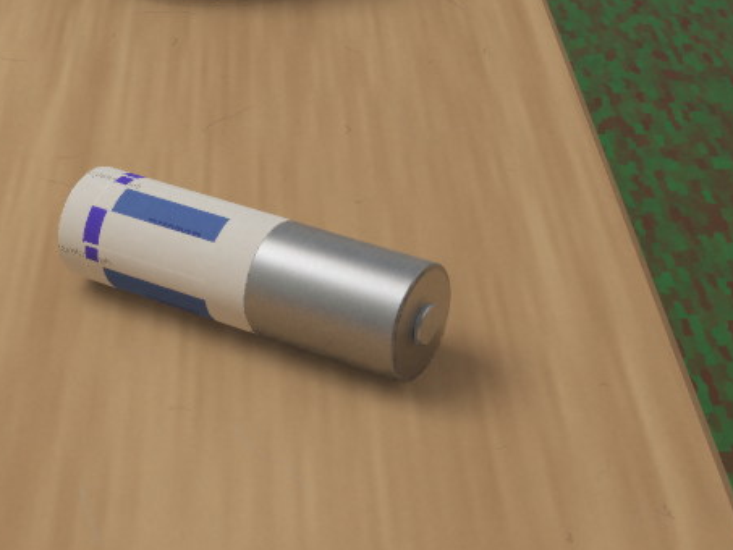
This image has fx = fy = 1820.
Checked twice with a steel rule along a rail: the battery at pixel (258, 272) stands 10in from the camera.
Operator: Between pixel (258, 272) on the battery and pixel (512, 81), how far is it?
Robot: It comes to 4.1in.
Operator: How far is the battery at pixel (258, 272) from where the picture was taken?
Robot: You said it's 10in.
